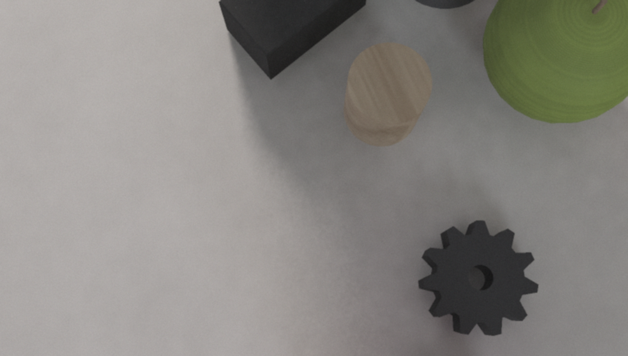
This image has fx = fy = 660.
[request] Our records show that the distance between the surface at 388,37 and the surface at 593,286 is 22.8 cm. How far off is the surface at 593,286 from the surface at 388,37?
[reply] 22.8 cm
